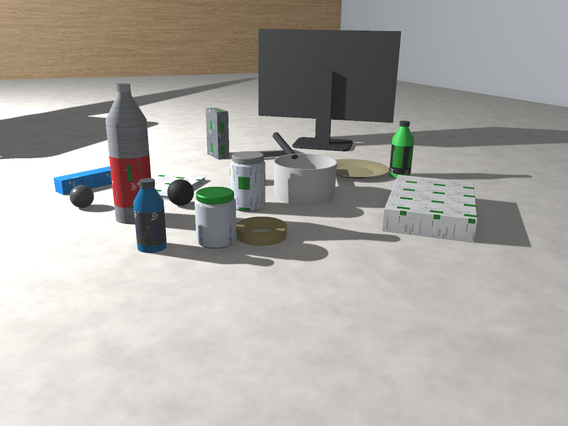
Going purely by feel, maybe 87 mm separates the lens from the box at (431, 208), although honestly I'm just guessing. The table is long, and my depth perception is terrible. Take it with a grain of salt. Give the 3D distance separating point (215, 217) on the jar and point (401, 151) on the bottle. 731 mm or so.
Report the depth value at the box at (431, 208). I'd estimate 1145 mm.
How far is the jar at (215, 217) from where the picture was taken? Depth: 1024 mm.
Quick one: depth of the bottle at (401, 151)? Roughly 1530 mm from the viewpoint.
